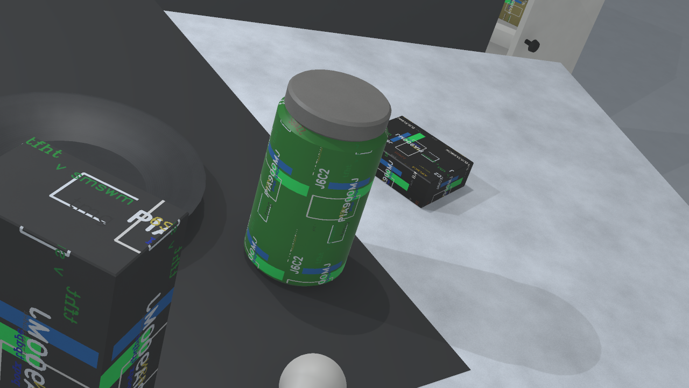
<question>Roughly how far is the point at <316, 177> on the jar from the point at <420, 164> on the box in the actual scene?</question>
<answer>21.5 centimetres</answer>
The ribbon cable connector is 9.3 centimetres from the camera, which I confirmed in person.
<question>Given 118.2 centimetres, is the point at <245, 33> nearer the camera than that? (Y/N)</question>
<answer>Y</answer>
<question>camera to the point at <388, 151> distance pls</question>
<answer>78.4 centimetres</answer>
